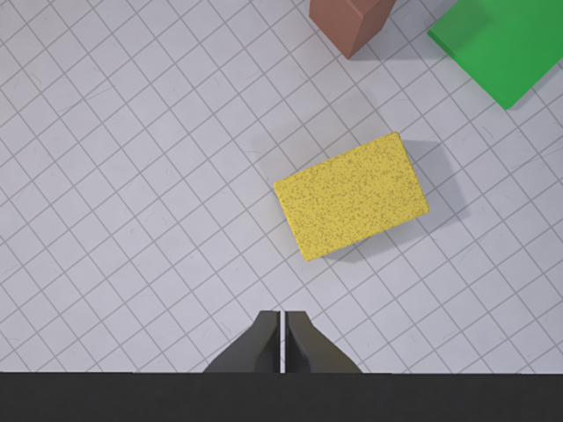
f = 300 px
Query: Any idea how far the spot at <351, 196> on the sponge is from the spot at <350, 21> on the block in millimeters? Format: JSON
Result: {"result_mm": 135}
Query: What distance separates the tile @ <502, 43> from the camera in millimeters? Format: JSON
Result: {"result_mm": 262}
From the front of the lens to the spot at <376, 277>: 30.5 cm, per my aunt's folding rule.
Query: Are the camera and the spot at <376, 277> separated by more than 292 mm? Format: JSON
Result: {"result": true}
